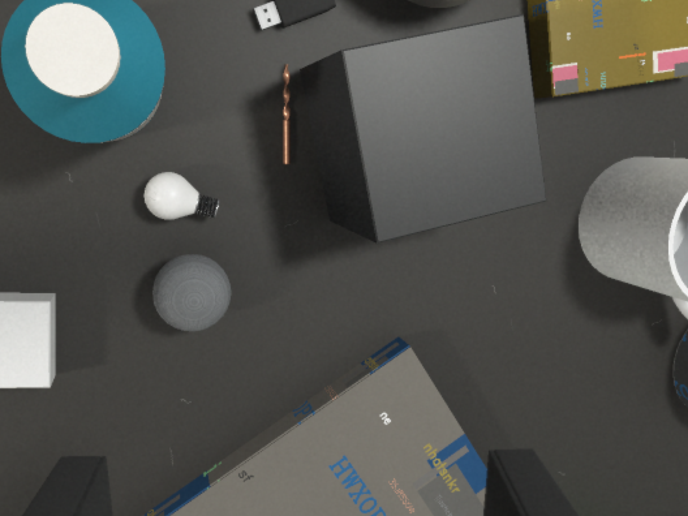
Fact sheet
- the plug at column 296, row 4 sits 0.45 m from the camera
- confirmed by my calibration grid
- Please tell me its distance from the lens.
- 0.45 m
